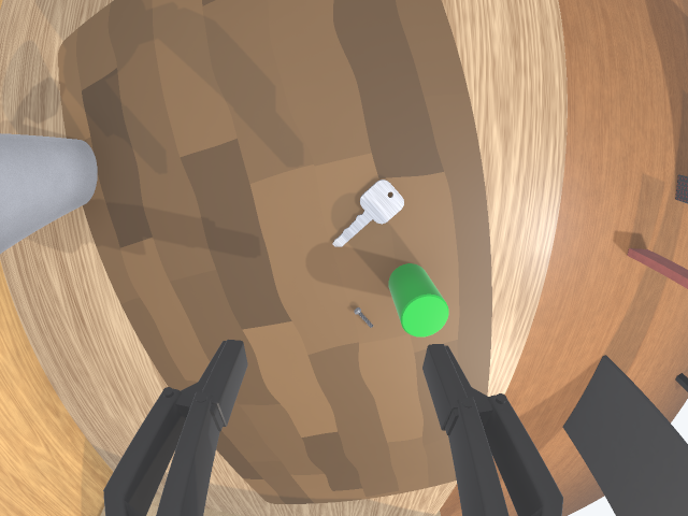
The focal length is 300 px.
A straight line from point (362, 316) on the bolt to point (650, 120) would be 153.1 centimeters long.
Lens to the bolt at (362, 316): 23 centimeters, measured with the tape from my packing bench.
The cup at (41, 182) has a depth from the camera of 12.1 centimeters.
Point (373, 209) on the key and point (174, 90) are 17.4 centimeters apart.
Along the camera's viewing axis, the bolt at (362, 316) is 23 centimeters out.
